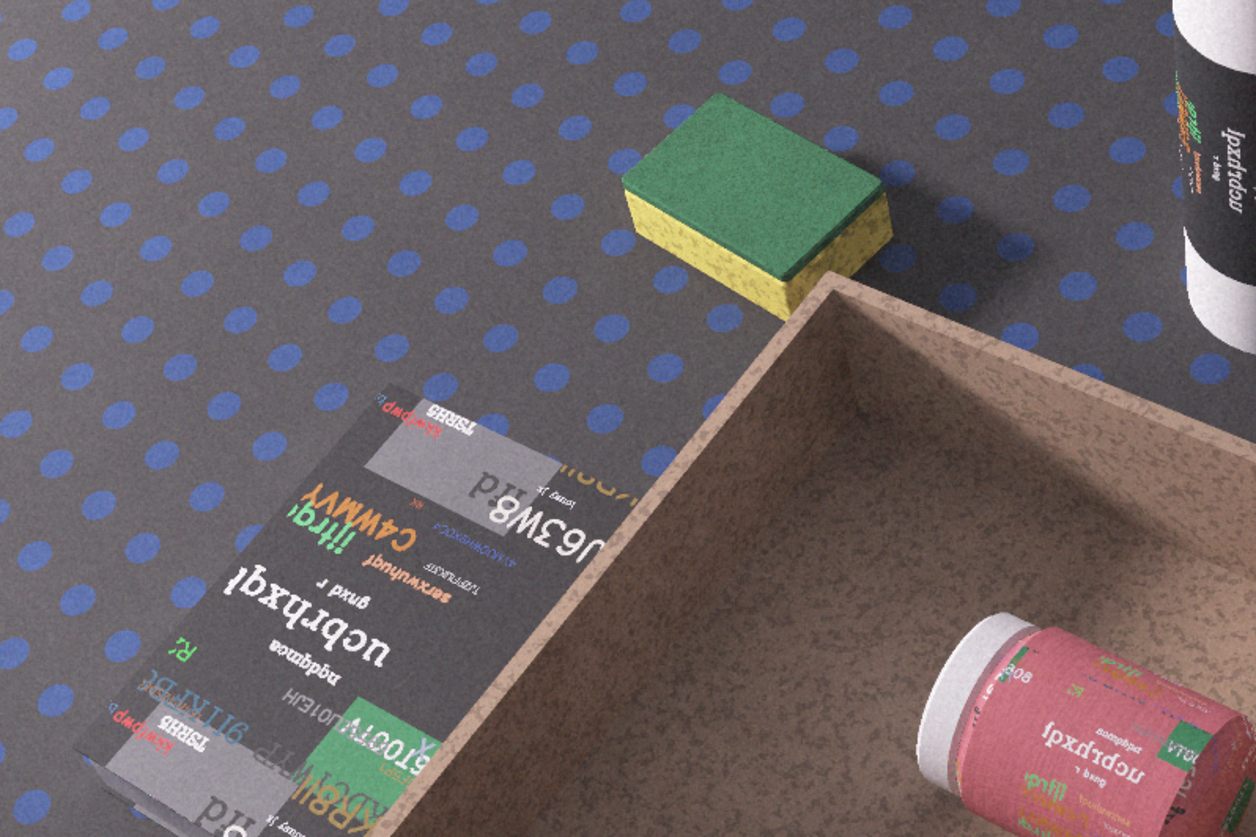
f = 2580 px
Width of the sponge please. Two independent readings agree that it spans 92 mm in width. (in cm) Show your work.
Actual size ≈ 9.2 cm, as given
No estimate is needed, so the answer is 9.2 cm.
